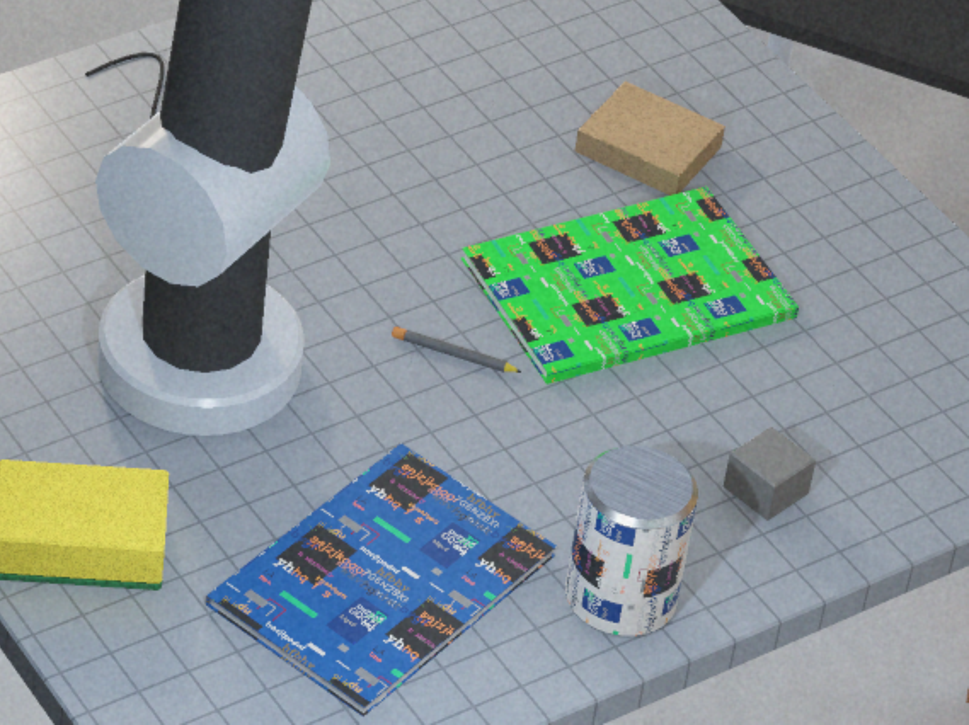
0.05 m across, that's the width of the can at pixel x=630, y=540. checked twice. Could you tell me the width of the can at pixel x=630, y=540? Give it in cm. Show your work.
Actual size ≈ 5.0 cm (from the question)
Answer: 5.0 cm
